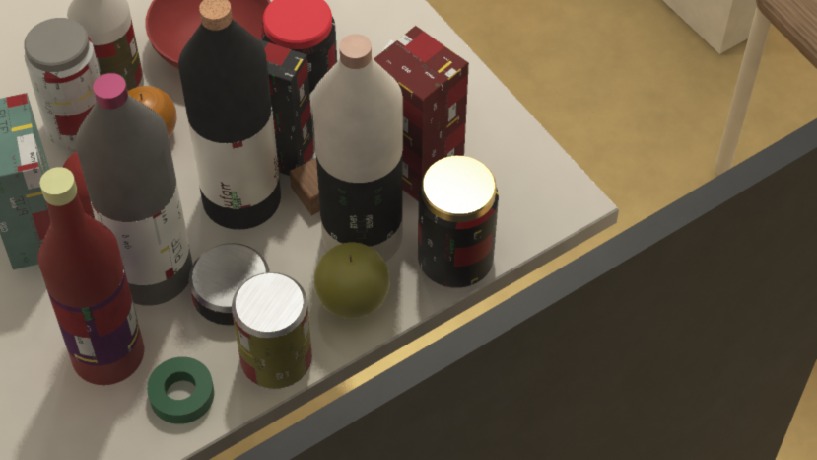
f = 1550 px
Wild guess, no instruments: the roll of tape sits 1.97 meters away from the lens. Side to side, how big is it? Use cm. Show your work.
Depth: about 155.2 cm
Edges: (149, 396), (212, 384)
Apparent span = sqrt((212 - 149)^2 + (396 - 384)^2) = 64 px
Actual span = depth * apparent span / focal length = 155.2 * 64 / 1550 = 6.4 cm
